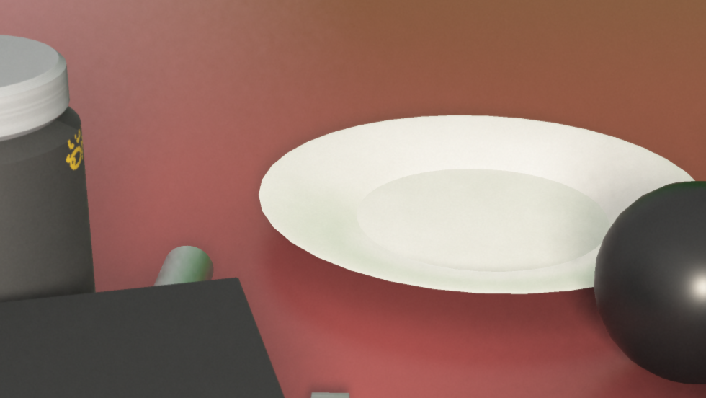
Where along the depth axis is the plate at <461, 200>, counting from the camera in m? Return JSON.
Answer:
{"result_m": 0.553}
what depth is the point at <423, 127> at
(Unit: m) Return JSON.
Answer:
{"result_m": 0.608}
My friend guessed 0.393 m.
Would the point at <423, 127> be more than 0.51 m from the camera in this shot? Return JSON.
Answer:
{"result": true}
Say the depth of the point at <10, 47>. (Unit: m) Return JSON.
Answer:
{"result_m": 0.388}
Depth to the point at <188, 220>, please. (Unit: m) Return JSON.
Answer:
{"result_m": 0.543}
